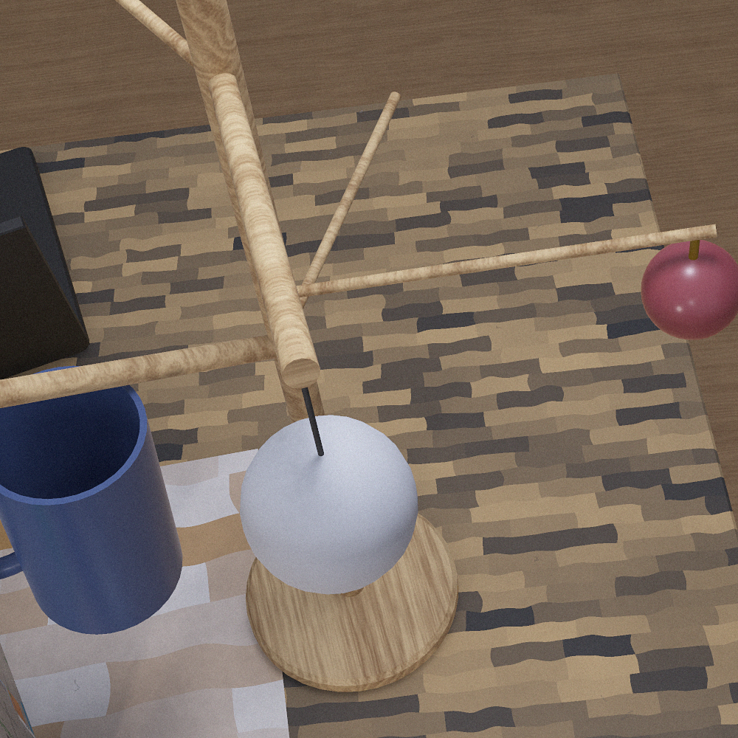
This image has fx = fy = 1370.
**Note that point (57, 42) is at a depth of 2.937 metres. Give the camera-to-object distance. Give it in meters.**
2.937 metres.

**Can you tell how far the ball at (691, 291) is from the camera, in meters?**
0.742 metres.

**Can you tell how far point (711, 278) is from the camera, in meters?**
0.741 metres.

